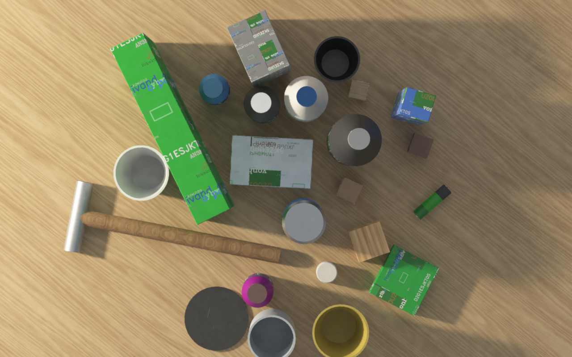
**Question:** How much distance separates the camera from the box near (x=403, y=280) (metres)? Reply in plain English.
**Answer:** The depth is 2.44 meters.

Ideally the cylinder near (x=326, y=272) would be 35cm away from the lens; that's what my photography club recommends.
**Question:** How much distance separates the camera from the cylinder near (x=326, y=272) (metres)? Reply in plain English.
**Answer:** It's roughly 2.44 meters from the lens.

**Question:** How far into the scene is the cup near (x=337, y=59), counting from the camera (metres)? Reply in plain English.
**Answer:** 2.46 meters or so.

